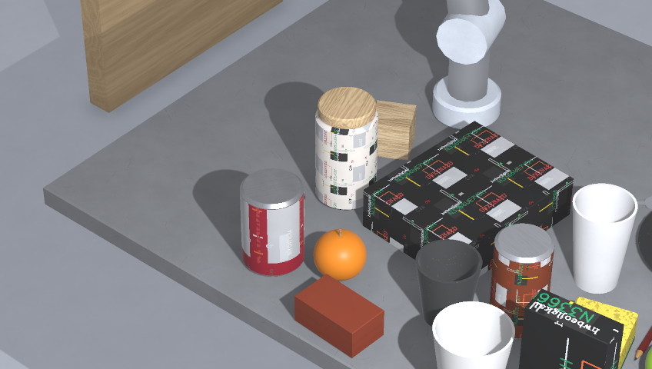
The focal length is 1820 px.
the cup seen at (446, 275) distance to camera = 6.8 feet
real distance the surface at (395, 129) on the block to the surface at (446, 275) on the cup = 0.9 feet
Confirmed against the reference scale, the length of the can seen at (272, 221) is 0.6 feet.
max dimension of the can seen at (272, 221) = 0.6 feet
